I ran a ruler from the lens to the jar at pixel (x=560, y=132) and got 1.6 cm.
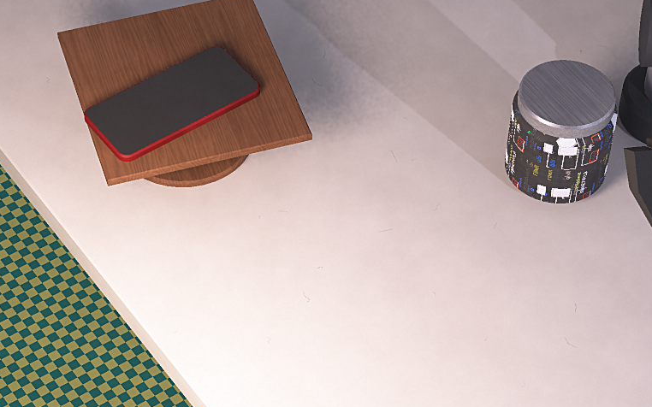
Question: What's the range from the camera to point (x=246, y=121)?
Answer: Approximately 1.61m

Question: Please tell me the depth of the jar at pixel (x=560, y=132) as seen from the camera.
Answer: I think there's been a mix-up: it looks like 1.58m, not 1.6 cm.

